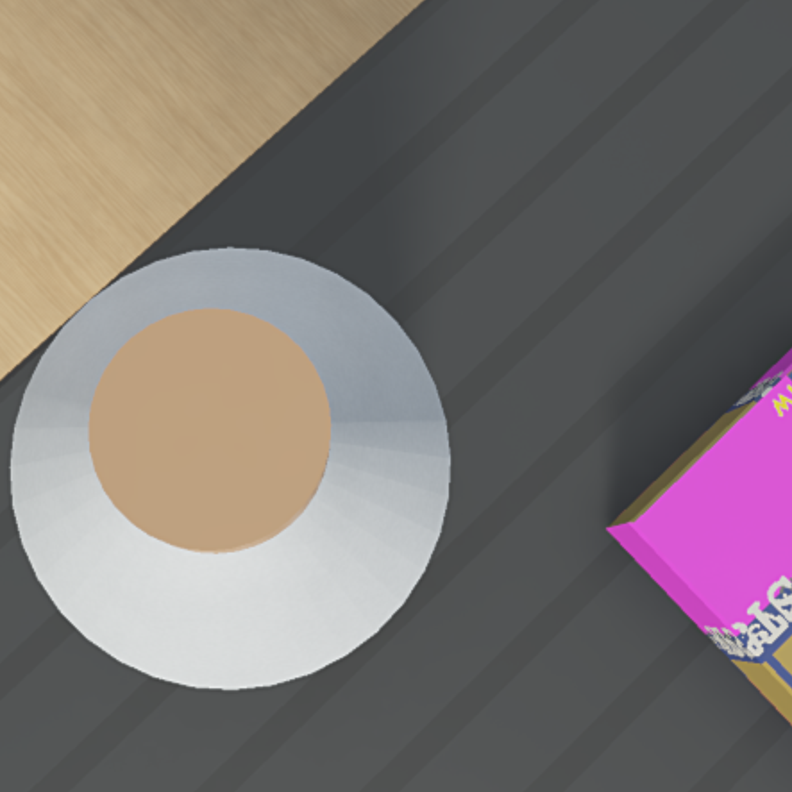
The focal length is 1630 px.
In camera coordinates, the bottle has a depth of 20 cm.
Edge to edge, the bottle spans 6.7 cm.
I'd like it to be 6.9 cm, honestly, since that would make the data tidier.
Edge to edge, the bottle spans 6.7 cm.
